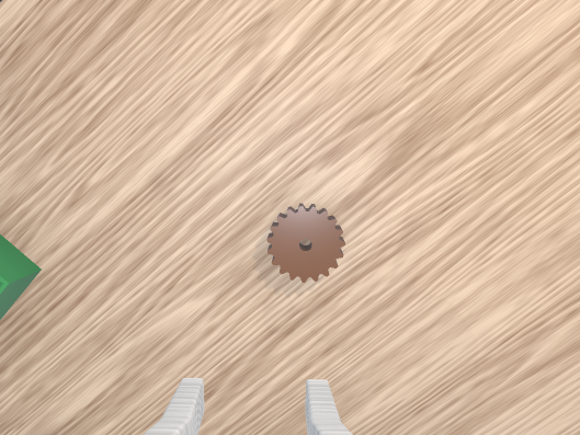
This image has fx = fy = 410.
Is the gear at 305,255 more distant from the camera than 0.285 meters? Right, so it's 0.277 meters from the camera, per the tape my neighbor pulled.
No
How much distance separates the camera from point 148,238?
0.297 meters
